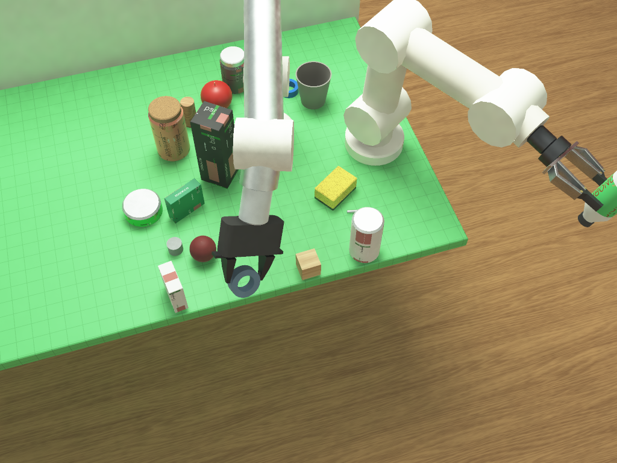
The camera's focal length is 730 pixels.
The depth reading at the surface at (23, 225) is 1.62 m.
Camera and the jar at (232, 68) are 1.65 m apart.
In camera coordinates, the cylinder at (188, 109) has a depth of 1.61 m.
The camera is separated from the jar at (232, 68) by 1.65 m.
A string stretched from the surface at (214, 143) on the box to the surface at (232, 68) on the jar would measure 0.28 m.
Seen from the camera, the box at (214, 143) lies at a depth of 1.45 m.
